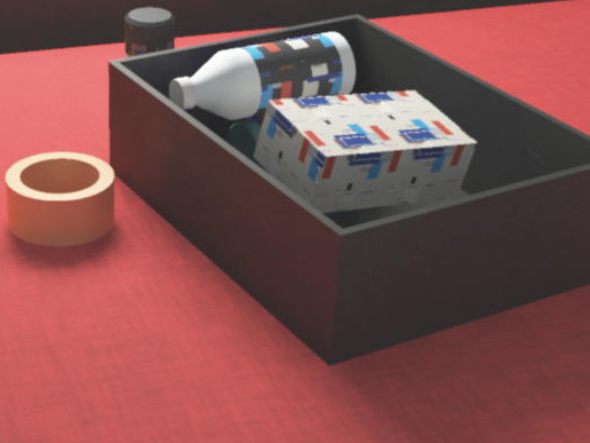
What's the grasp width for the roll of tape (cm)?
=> The roll of tape measures 9.9 centimeters across.
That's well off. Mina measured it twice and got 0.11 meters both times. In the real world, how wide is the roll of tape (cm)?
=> Width-wise, the roll of tape comes in at 11 centimeters.
